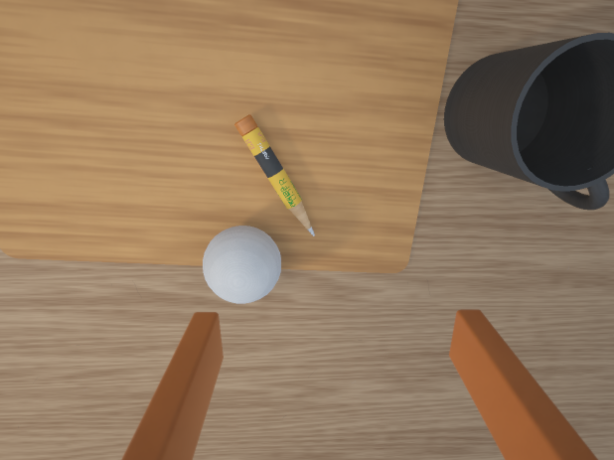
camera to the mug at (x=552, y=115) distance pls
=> 10.4 inches
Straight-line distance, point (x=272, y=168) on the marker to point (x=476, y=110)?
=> 5.4 inches
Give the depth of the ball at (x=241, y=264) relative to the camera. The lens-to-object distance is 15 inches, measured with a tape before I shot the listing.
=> 15 inches
